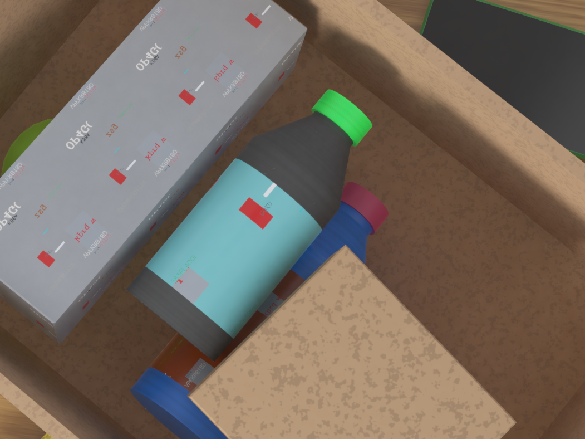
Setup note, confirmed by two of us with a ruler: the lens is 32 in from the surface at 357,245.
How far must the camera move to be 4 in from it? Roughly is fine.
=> Going by the figure you gave, it's 28 in.
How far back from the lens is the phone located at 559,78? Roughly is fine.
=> It's 35 in away.
